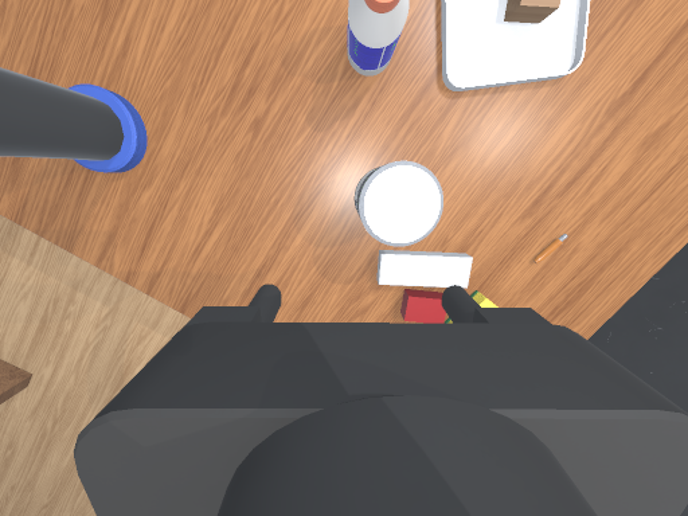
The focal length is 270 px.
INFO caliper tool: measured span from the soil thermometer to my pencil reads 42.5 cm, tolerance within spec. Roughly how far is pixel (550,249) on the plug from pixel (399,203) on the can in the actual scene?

about 24.8 cm

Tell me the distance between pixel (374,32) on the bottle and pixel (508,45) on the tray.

about 17.5 cm

